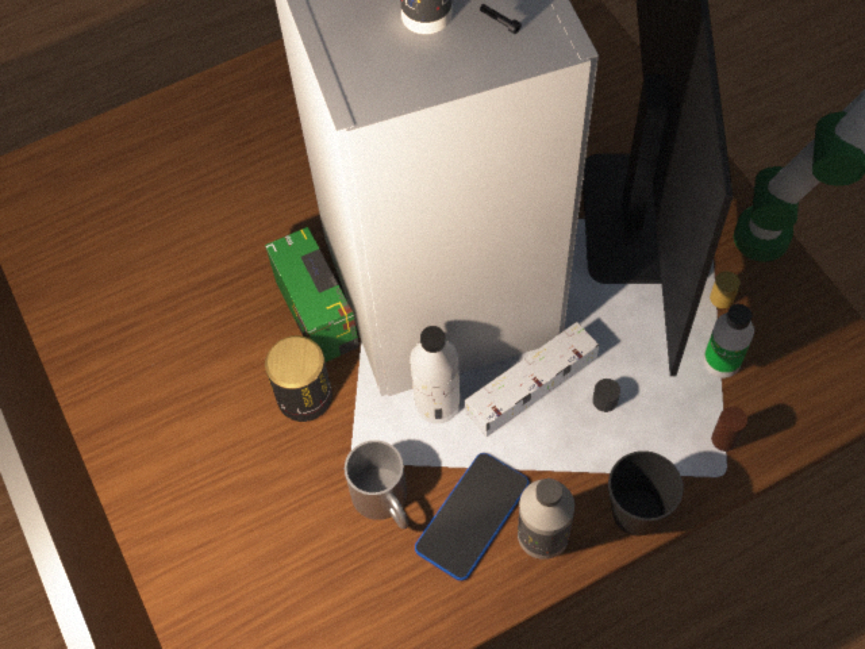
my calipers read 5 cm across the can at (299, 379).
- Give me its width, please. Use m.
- 0.05 m
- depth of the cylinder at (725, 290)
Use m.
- Approx. 1.17 m
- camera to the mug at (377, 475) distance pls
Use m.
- Approx. 1.13 m
